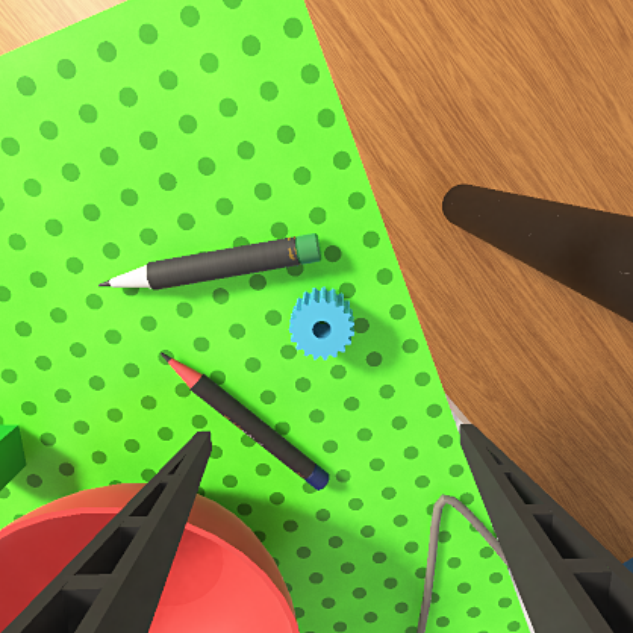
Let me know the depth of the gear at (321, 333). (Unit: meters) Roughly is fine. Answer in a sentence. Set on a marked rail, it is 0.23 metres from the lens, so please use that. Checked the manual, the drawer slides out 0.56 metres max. It's 0.23 metres.
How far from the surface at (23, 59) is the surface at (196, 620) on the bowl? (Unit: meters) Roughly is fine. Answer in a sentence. It comes to 0.31 metres.
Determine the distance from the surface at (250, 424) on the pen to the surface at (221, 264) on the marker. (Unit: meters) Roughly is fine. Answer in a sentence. It comes to 0.09 metres.
